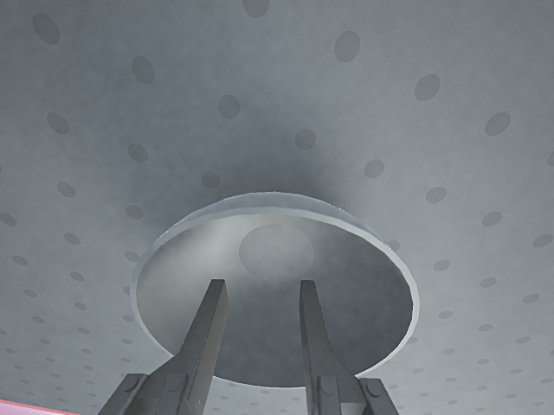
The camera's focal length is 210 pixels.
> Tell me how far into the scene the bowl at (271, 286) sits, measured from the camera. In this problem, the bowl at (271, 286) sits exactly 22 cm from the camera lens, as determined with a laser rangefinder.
22 cm
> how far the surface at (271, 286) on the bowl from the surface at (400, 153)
17.2 cm
